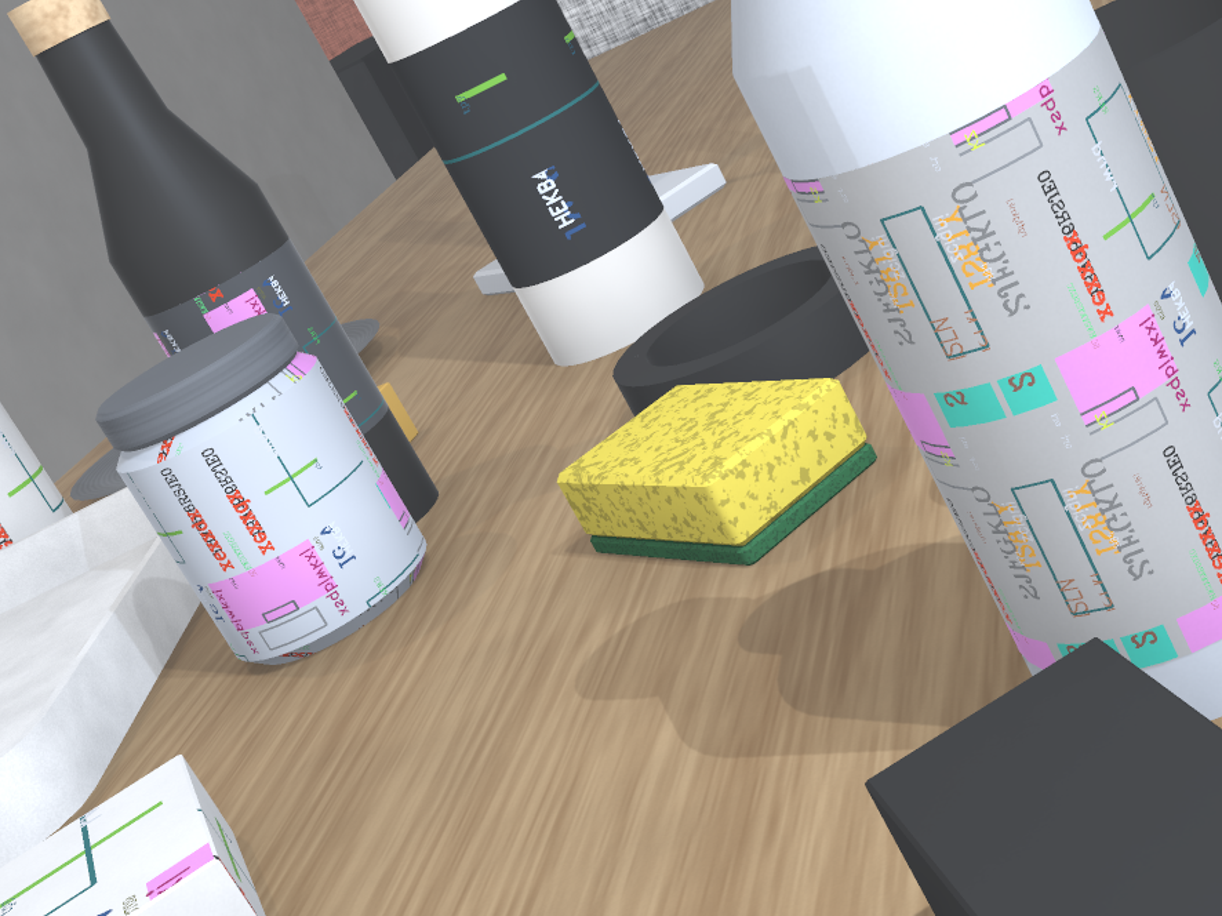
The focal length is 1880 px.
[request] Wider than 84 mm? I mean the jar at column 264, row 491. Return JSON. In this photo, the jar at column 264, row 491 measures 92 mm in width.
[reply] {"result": true}
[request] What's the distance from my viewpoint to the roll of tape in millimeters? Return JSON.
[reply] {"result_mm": 921}
